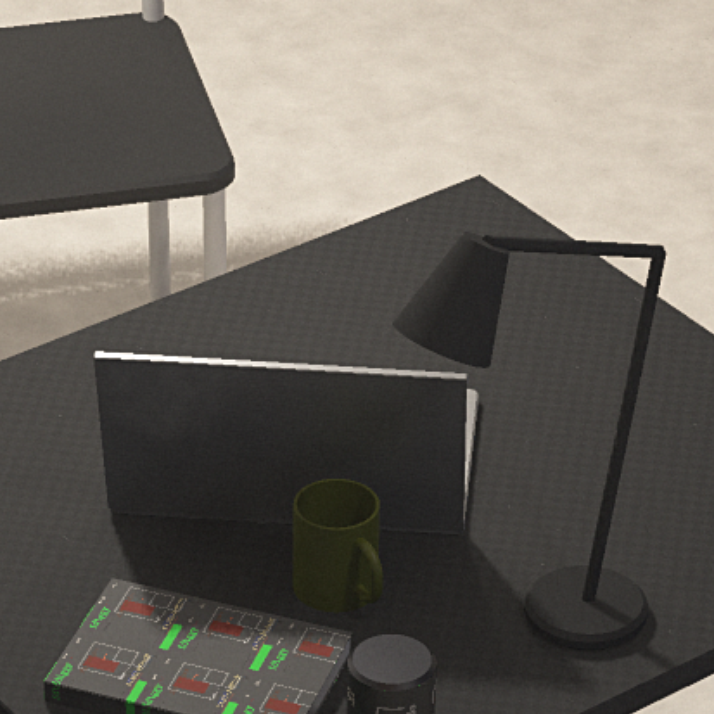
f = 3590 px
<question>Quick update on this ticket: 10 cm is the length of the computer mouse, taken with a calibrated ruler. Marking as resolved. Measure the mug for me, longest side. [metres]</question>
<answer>0.12 meters</answer>
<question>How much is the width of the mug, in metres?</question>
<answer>0.08 meters</answer>
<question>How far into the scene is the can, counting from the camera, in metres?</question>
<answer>2.97 meters</answer>
